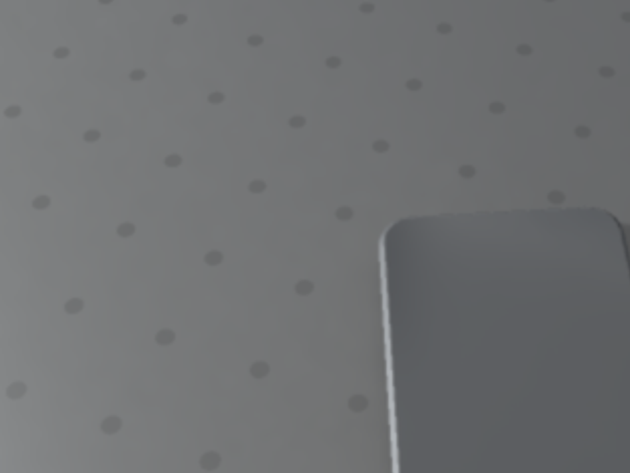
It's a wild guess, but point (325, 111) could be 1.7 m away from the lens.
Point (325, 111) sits 0.379 m from the camera.
